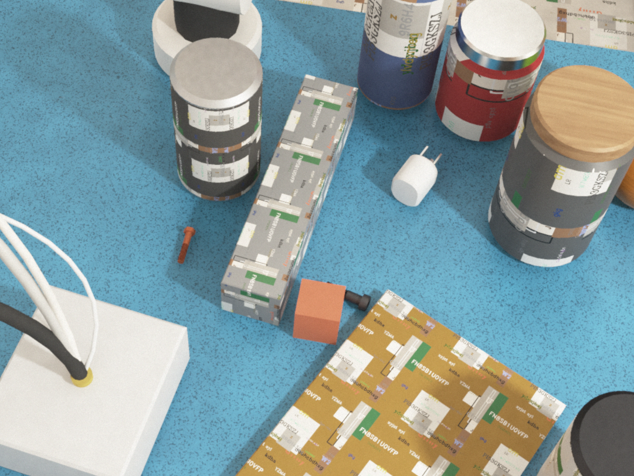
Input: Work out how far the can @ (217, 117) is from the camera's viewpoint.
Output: 75 cm
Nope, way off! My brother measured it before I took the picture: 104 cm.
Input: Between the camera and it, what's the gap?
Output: 104 cm
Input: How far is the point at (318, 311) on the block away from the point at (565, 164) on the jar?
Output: 27 cm
